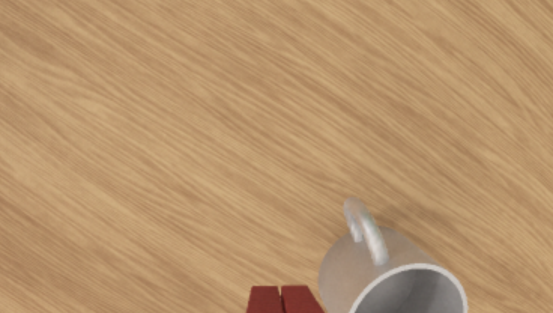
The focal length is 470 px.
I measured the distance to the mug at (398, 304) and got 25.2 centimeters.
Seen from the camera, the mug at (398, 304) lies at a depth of 25.2 centimeters.
